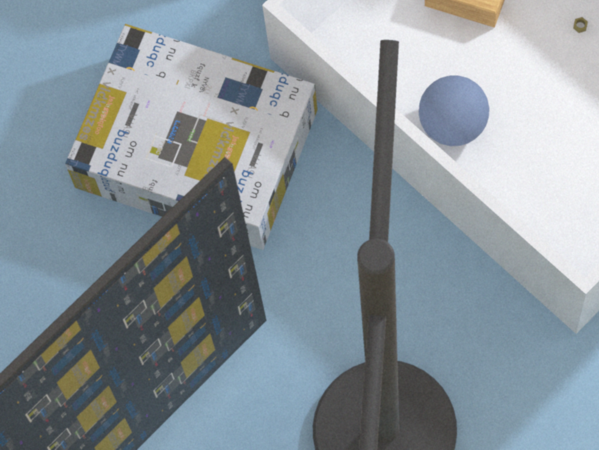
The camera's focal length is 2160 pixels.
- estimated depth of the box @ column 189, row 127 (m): 2
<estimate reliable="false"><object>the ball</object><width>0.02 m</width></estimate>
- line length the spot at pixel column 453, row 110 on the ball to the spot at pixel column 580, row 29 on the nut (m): 0.17
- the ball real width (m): 0.07
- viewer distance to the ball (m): 2
